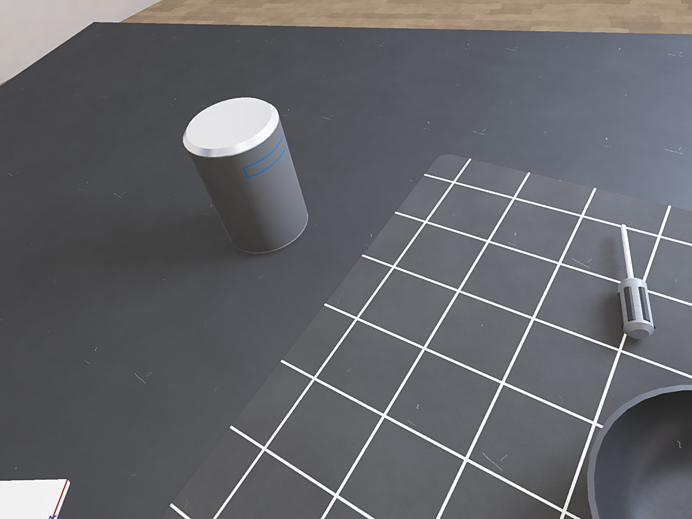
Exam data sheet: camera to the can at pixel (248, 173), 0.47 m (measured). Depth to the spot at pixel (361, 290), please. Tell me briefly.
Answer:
The camera is 0.497 m from the spot at pixel (361, 290).
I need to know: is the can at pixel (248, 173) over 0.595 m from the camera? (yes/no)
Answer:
no
